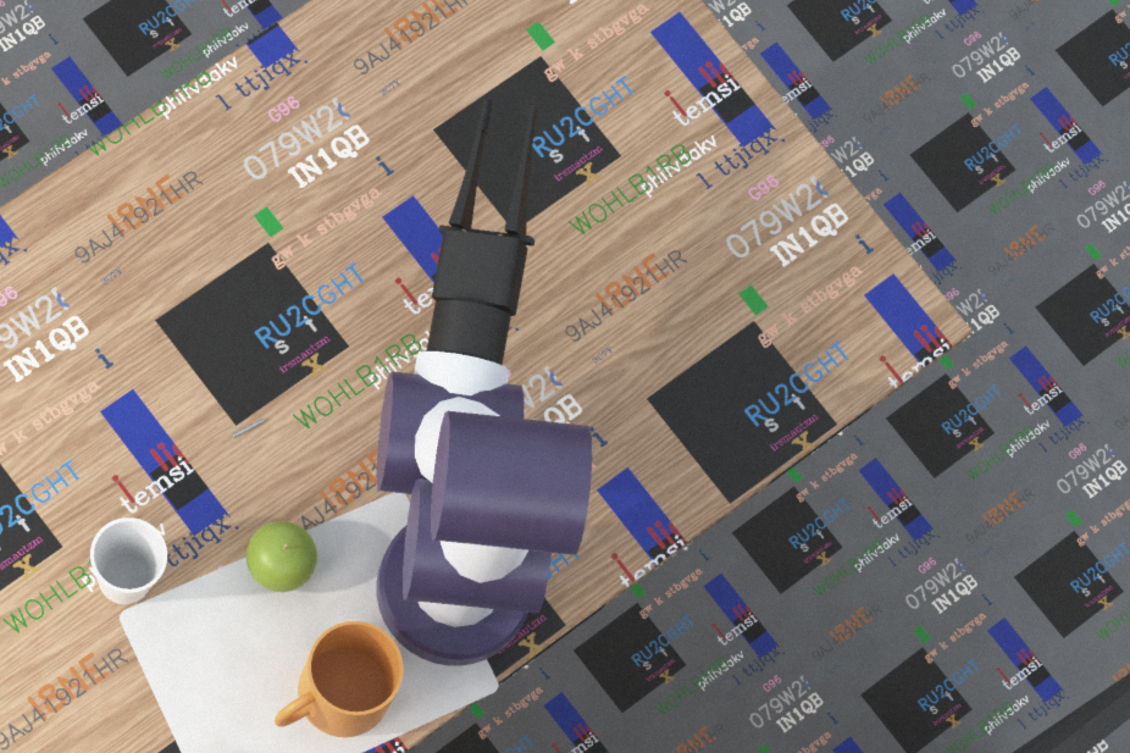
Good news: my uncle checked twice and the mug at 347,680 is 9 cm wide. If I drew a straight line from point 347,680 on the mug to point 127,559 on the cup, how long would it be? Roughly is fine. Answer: around 24 cm
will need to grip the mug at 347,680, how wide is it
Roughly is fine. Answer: 9 cm
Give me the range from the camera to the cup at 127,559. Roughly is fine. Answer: around 339 cm
